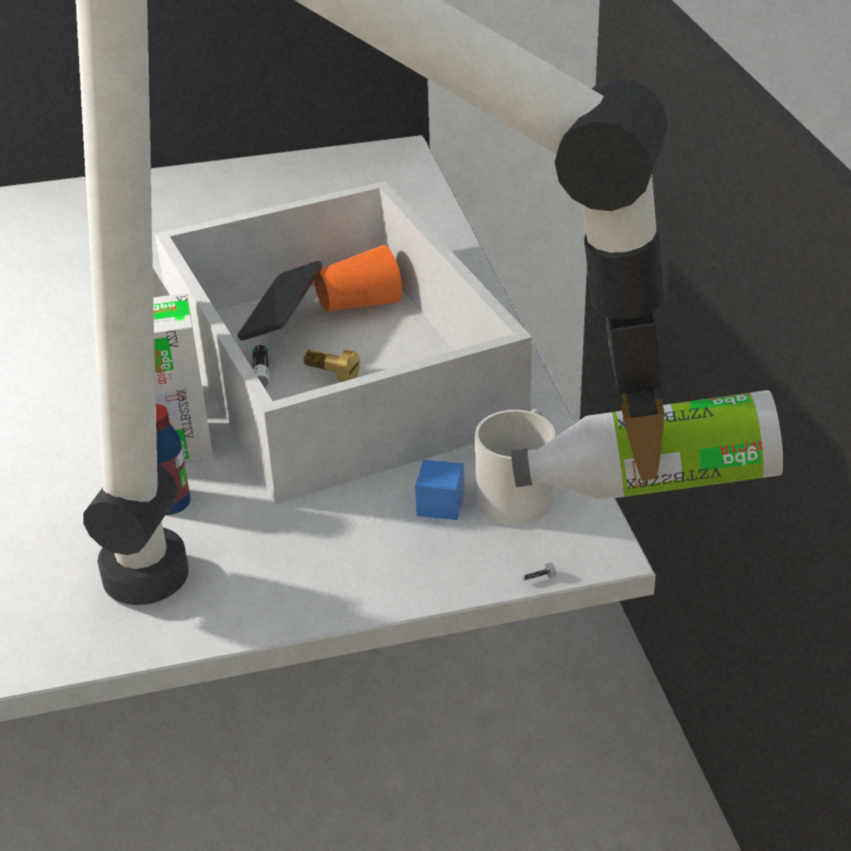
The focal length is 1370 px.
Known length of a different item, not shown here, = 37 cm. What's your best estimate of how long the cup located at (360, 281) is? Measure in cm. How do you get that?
Distance ~ 168.6 cm
Edge pixels: (318, 297), (399, 270)
Size in the image = sqrt((399 - 318)**2 + (297 - 270)**2) = 85 px
True size = distance * size in the image / focal length = 168.6 * 85 / 1370 = 10.5 cm
